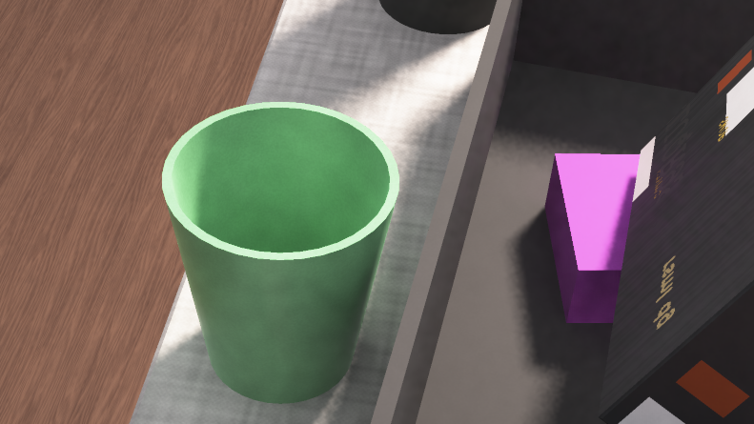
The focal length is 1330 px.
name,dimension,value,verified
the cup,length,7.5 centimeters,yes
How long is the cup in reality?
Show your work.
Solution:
True size = 7.5 cm (given)
So the length is 7.5 cm.
